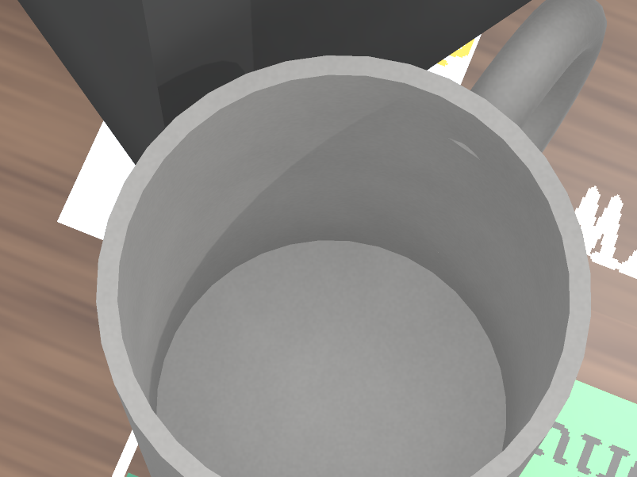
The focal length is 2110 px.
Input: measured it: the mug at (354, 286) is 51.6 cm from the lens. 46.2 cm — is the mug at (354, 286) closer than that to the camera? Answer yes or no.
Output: No.
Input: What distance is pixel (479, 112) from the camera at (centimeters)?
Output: Approx. 40.2 cm.
